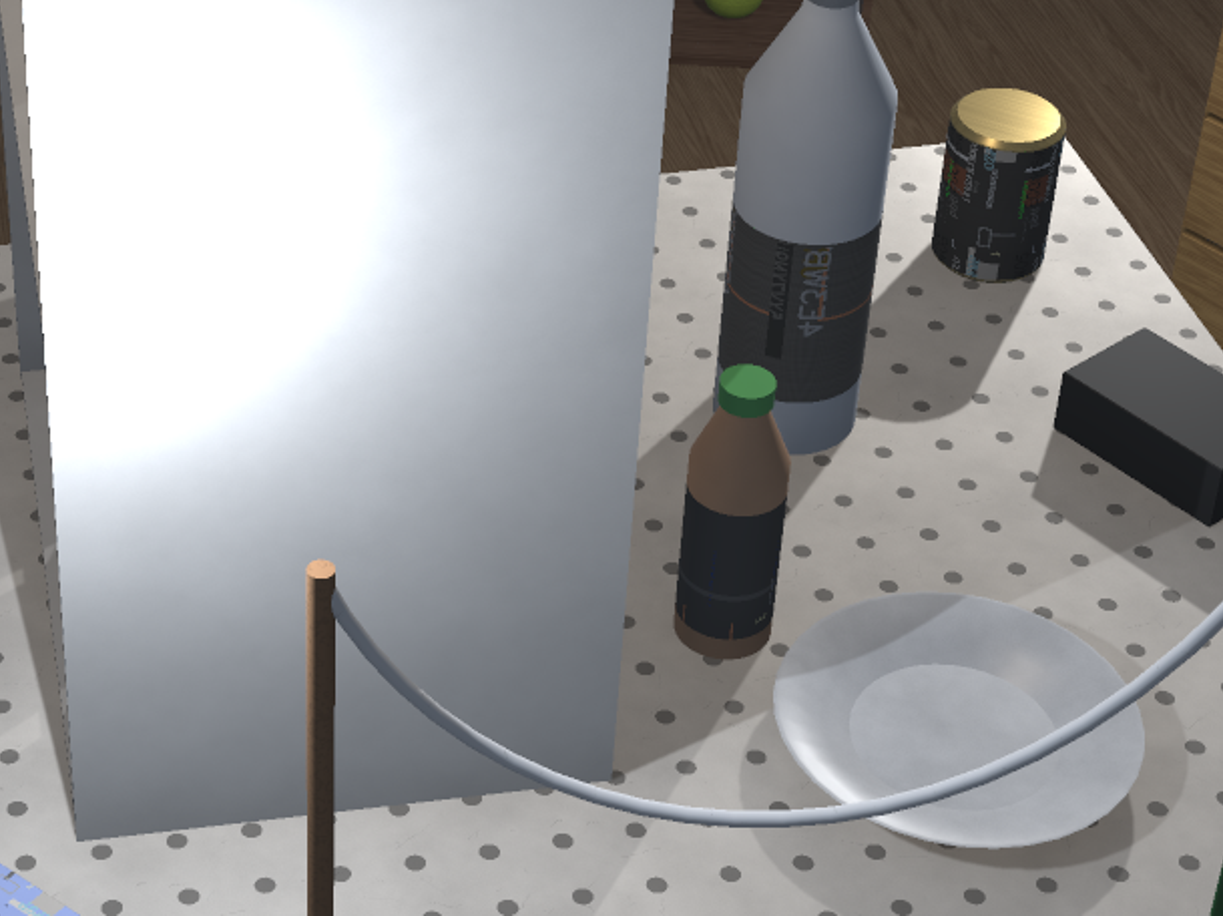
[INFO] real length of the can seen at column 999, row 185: 13 centimeters.
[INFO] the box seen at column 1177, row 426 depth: 176 centimeters.
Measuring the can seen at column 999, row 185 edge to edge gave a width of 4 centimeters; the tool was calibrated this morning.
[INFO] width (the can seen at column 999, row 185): 4 centimeters.
